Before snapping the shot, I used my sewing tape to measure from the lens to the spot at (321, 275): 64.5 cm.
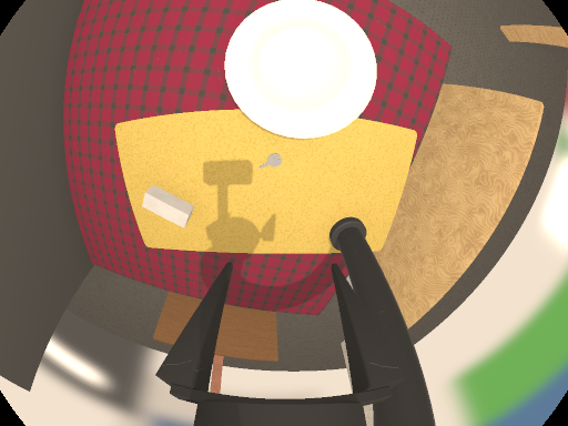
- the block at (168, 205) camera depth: 43.4 cm
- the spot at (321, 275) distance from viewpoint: 64.5 cm
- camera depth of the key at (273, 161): 44 cm
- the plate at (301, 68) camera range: 33.8 cm
